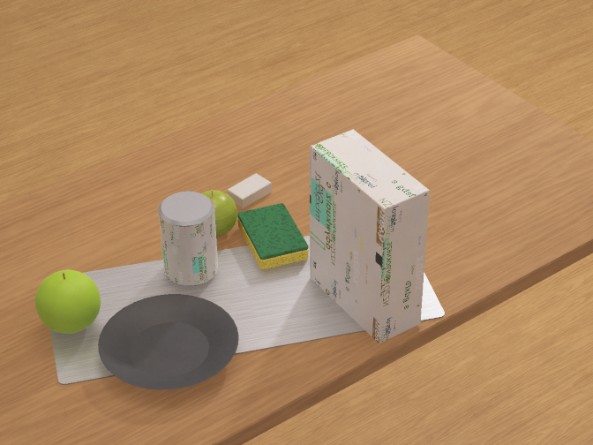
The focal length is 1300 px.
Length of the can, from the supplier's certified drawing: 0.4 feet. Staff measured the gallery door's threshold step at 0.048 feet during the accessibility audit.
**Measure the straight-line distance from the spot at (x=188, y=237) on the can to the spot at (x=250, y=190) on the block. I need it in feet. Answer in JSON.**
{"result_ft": 0.7}

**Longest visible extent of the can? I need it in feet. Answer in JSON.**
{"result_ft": 0.4}

